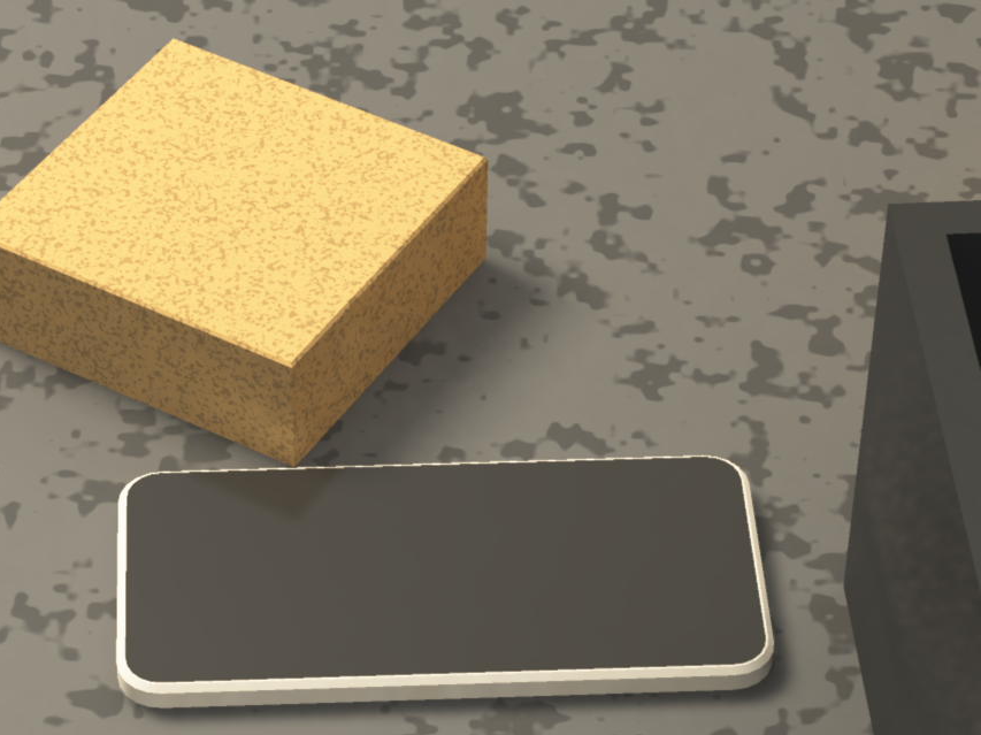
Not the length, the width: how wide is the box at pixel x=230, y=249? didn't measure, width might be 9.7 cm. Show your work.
Distance: about 99.3 cm
Opposite edges: (39, 163), (422, 326)
Span in pixels = sqrt((422 - 39)^2 + (326 - 163)^2) = 416 px
Focal length: about 3840 px
True span = distance * span in pixels / focal length = 99.3 * 416 / 3840 = 10.8 cm
